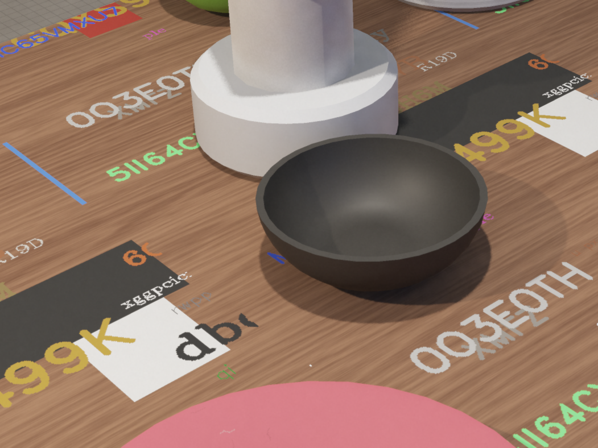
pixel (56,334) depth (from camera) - 520 millimeters
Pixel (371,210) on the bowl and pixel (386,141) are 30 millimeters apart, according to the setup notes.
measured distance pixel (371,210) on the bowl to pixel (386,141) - 30 millimeters
